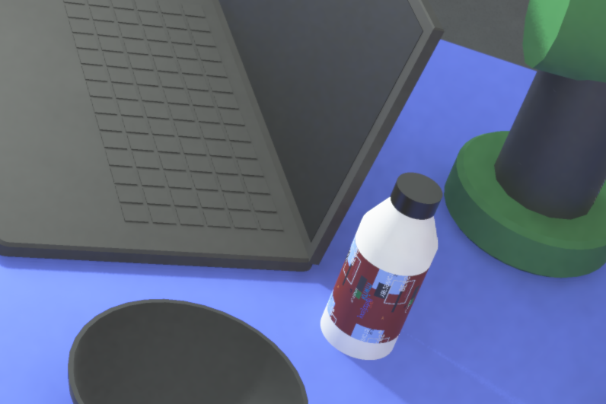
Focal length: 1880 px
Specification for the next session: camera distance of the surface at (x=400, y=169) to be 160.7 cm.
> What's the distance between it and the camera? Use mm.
1390
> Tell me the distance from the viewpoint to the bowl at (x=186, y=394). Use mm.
1131
